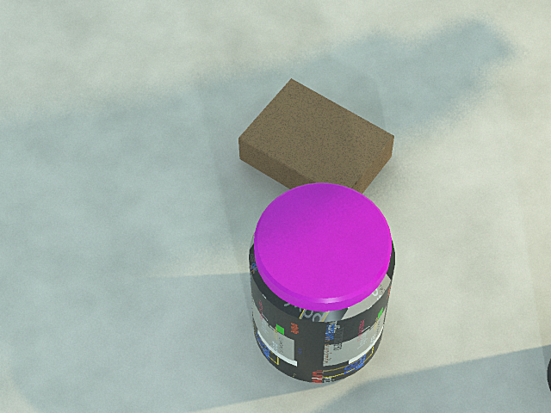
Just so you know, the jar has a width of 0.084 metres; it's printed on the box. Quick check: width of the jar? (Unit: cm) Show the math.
Physical span ≈ 8.4 cm (given)
Answer: 8.4 cm
